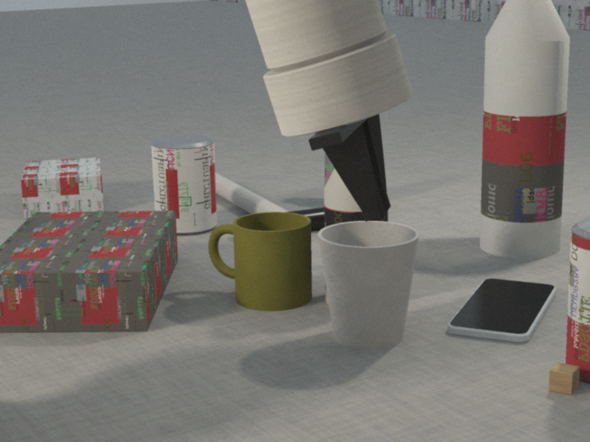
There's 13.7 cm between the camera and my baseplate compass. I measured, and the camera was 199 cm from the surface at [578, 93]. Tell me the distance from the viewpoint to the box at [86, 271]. roughly 81.8 cm
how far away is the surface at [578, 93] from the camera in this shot 199 cm
